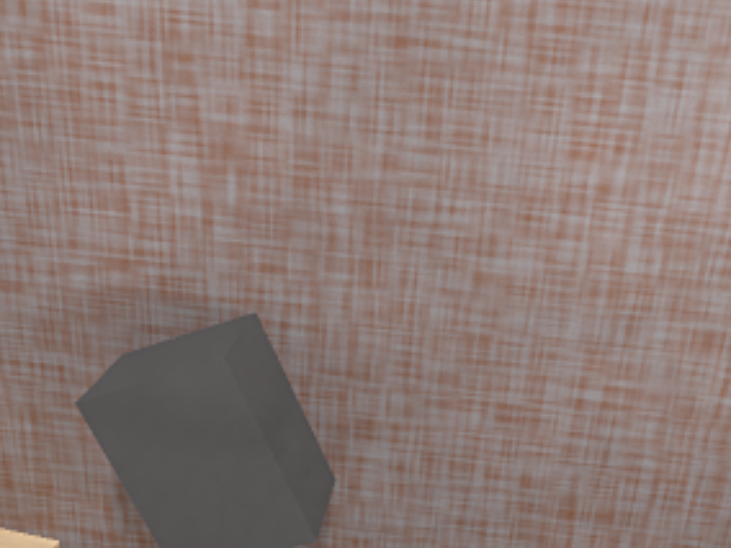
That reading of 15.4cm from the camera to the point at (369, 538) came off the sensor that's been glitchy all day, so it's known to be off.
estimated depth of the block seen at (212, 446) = 15.8cm
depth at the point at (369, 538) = 18.7cm
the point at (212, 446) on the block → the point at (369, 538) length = 5.1cm
